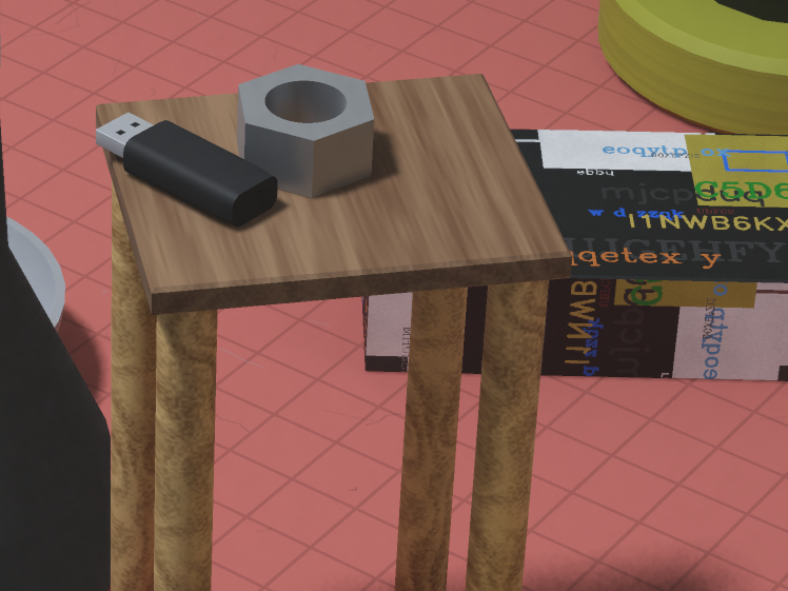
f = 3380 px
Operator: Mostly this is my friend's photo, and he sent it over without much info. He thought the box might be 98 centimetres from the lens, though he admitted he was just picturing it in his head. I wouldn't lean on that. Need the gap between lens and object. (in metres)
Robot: Its depth is about 1.075 metres.
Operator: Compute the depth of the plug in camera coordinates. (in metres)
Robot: Around 0.829 metres.
